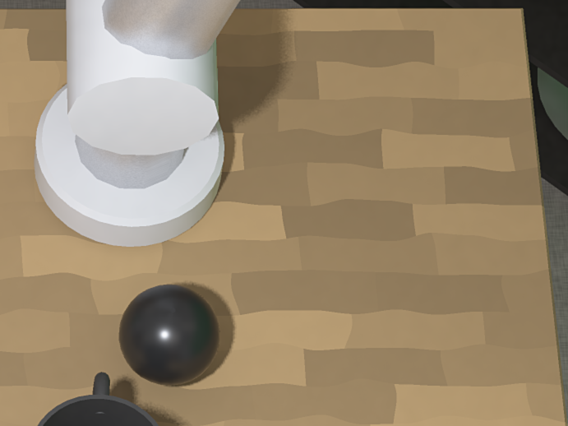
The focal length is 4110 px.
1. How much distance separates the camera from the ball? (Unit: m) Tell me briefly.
Its depth is about 2.67 m.
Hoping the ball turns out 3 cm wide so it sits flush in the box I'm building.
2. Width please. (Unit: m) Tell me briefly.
Approximately 0.07 m.
